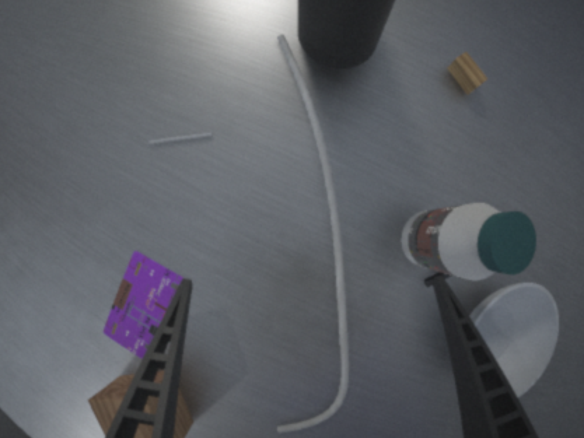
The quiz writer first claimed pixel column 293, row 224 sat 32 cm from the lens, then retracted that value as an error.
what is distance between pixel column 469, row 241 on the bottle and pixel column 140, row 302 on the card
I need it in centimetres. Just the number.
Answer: 23.8
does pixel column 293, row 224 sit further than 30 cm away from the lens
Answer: No
